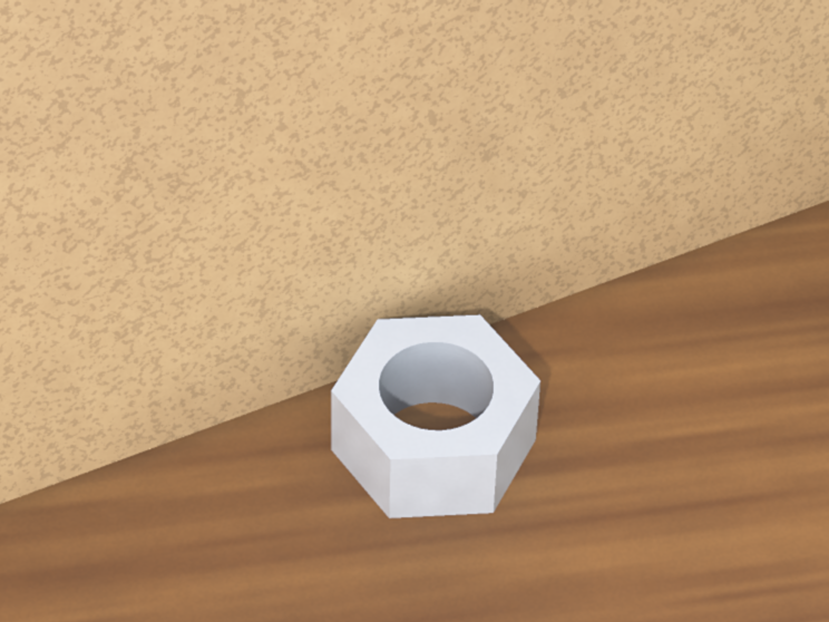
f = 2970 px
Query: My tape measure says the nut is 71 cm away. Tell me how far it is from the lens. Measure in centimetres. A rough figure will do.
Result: 71 cm
